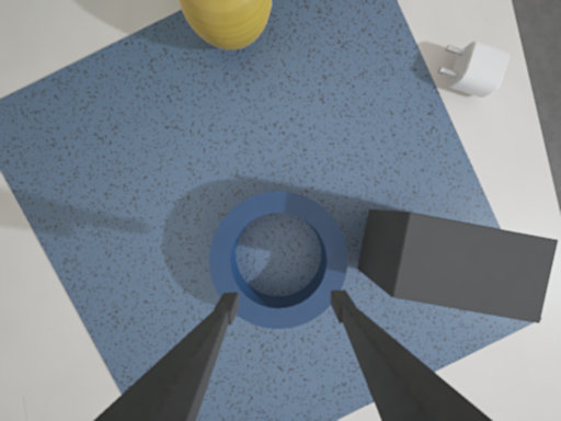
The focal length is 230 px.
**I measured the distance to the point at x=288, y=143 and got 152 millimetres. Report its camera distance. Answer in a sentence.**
The point at x=288, y=143 has a depth from the camera of 152 millimetres.

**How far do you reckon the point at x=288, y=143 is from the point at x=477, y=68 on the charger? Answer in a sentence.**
The distance from the point at x=477, y=68 on the charger to the point at x=288, y=143 is 121 millimetres.

